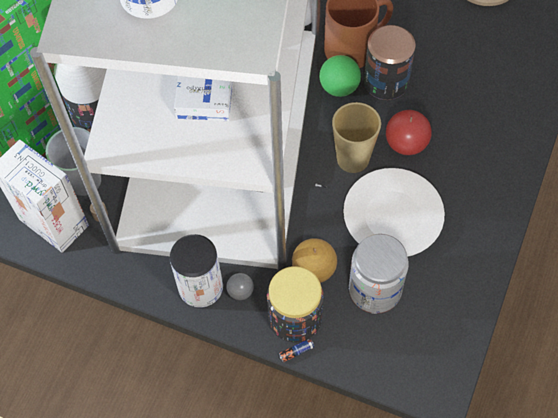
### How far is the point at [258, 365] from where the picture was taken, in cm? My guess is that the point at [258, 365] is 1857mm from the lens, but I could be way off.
Around 231.6 centimetres.

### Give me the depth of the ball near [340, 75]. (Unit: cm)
Around 155 centimetres.

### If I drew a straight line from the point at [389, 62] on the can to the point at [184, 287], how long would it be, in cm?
Around 47.3 centimetres.

